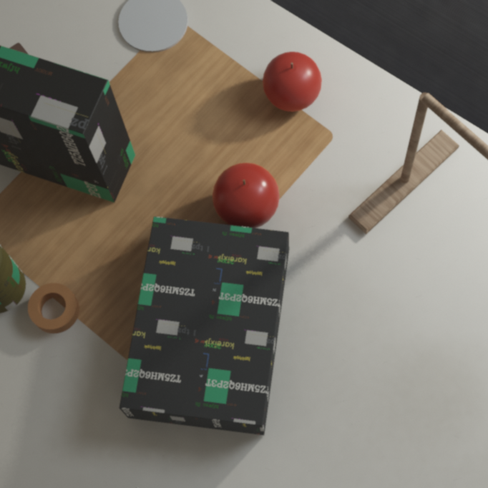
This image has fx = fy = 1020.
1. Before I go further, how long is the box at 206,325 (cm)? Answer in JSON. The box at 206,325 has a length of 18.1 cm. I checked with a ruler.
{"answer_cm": 18.1}
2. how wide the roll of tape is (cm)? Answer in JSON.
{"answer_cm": 4.8}
